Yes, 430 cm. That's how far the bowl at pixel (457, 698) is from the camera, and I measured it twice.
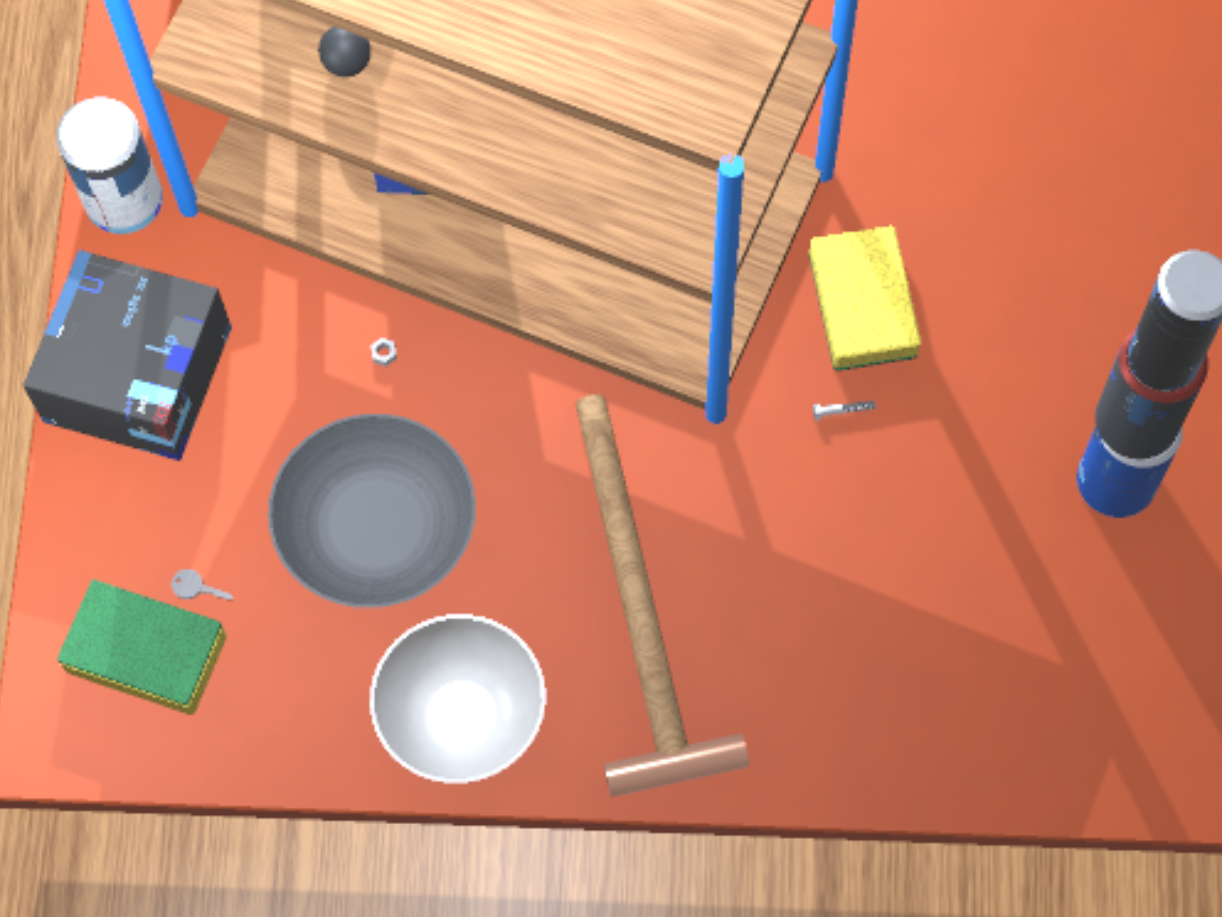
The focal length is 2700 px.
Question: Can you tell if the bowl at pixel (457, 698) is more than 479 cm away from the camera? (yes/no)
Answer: No

